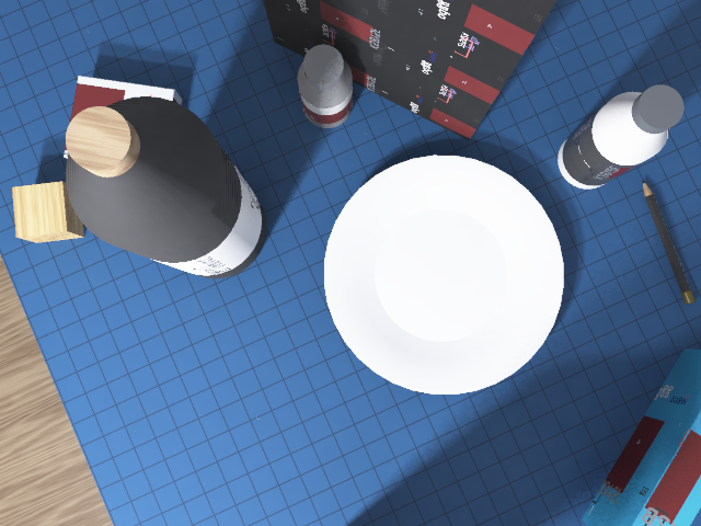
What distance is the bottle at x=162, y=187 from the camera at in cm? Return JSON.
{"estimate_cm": 39.5}

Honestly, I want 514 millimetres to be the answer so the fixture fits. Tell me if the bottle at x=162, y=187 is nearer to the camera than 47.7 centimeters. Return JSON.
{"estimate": true}

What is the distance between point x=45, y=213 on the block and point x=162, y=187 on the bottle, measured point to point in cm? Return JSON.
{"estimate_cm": 27.4}

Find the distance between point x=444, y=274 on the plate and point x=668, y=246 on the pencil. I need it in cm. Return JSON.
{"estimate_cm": 19.2}

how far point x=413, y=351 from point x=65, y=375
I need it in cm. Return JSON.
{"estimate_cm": 29.5}

